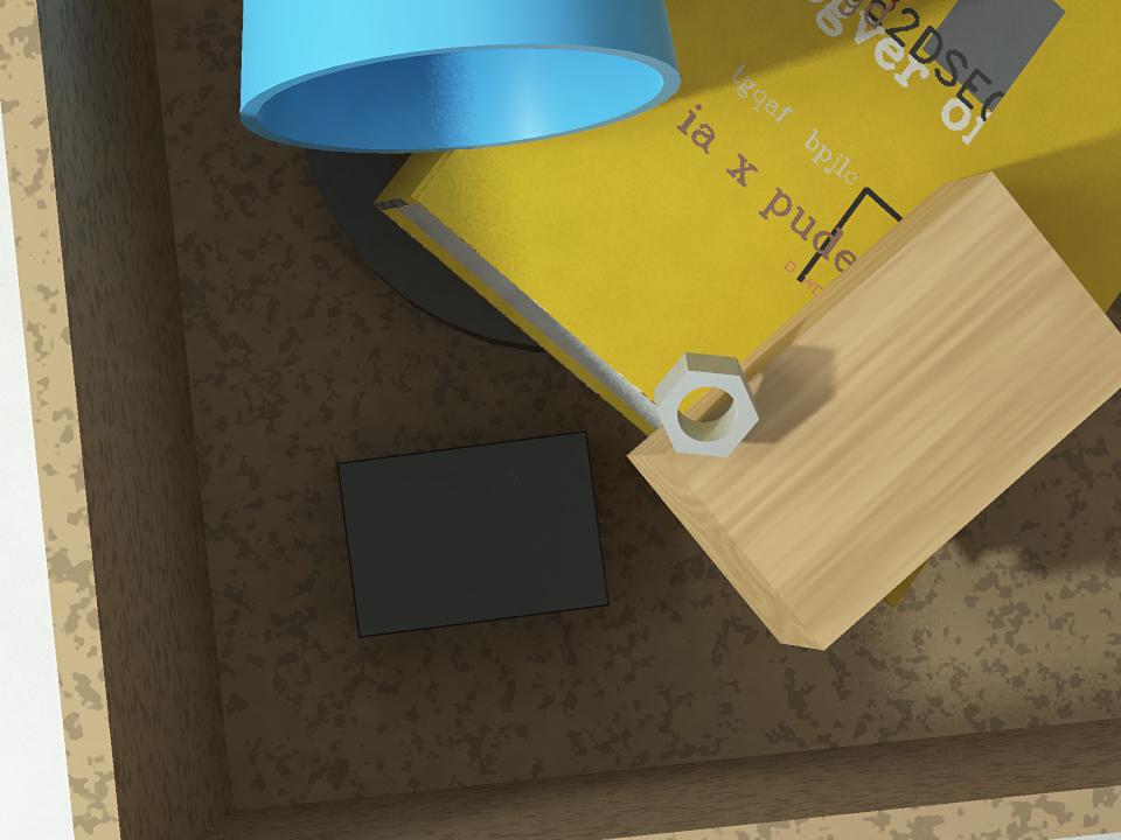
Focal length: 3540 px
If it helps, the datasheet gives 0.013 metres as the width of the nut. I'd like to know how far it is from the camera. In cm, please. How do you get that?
Real size = 1.3 cm (your figure)
Edge pixels: (663, 423), (748, 386)
Size in pixels = sqrt((748 - 663)^2 + (423 - 386)^2) = 93 px
Depth = focal length * real size / size in pixels = 3540 * 1.3 / 93 = 49.5 cm
